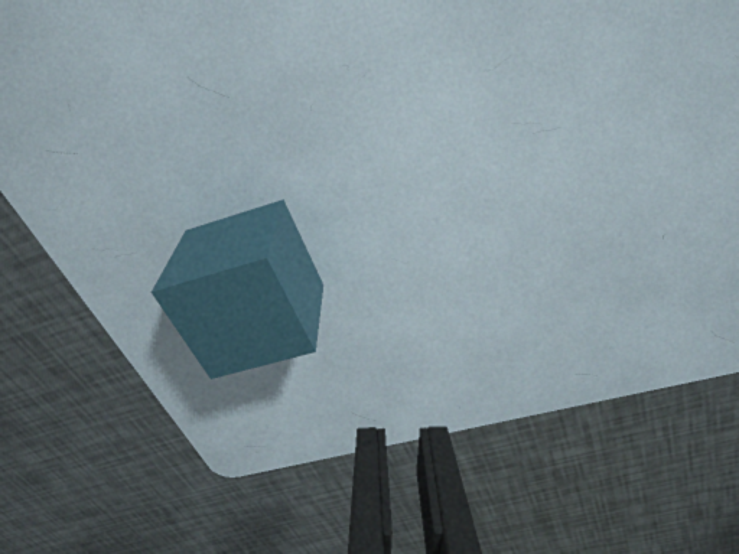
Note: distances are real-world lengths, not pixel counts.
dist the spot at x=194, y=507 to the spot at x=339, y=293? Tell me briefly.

Roughly 0.169 m in a straight line.

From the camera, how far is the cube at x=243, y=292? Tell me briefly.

0.177 m, roughly.

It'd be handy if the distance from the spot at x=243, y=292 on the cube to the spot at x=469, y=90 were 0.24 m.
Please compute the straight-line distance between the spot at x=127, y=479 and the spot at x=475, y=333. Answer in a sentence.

It's about 0.201 m.

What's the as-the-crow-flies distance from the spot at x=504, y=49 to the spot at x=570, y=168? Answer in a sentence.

It's about 0.049 m.

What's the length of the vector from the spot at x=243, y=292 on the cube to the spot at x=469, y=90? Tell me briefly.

Straight line: 0.098 m.

